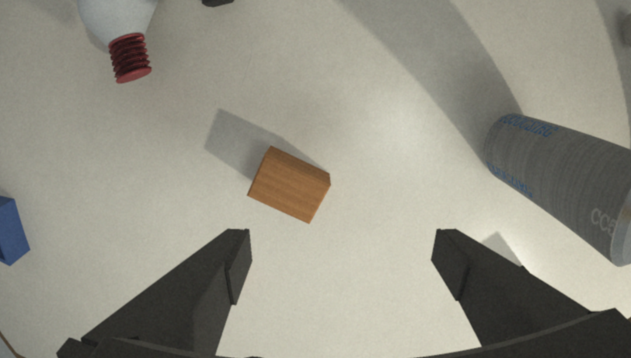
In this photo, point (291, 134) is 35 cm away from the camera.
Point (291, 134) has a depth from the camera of 35 cm.
